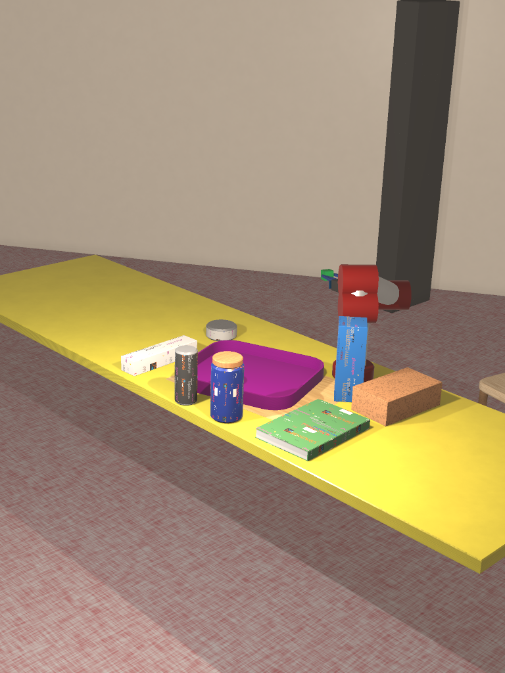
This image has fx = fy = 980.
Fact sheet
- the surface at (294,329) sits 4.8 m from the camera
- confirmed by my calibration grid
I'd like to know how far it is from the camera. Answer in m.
4.8 m
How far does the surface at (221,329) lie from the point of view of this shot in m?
2.6 m
